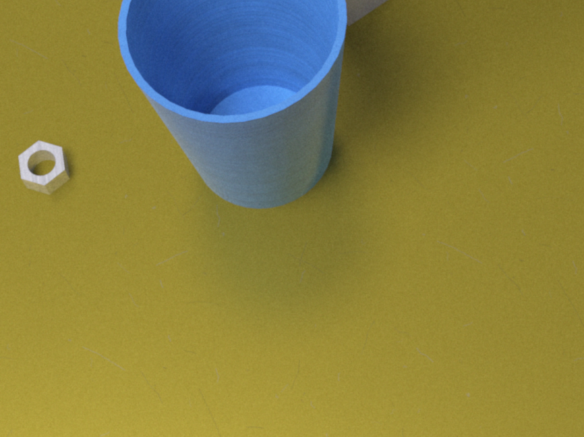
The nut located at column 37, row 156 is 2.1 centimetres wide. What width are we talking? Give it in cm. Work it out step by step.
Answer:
True size = 2.1 cm (given)
So the width is 2.1 cm.
